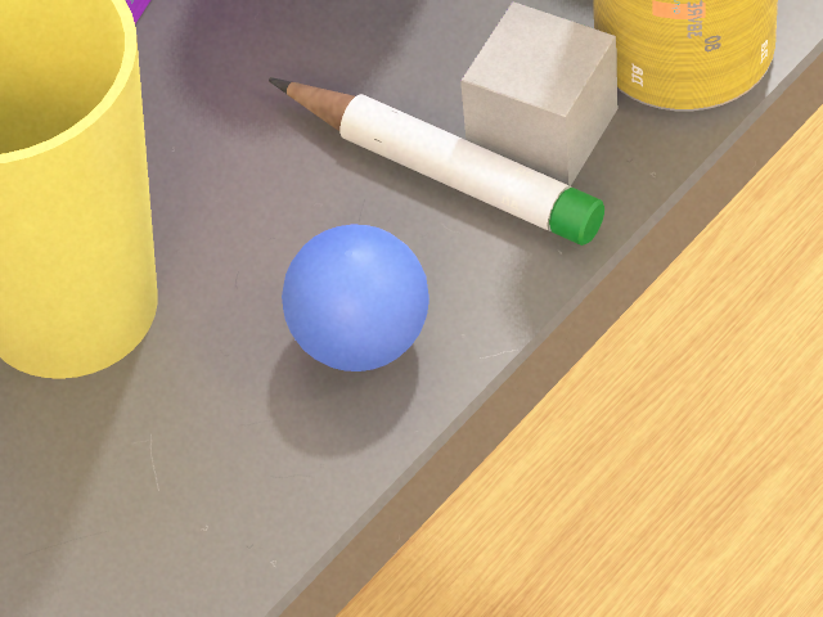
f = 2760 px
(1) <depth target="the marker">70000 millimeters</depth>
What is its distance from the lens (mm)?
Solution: It looks closer to 784 millimeters, so I'd double-check that 70000 millimeters.
